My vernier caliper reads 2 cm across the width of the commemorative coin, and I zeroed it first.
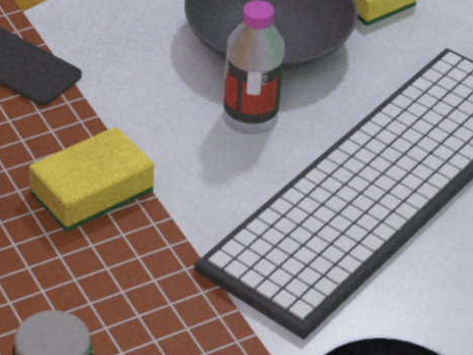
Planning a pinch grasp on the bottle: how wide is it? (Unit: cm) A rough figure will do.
6 cm.

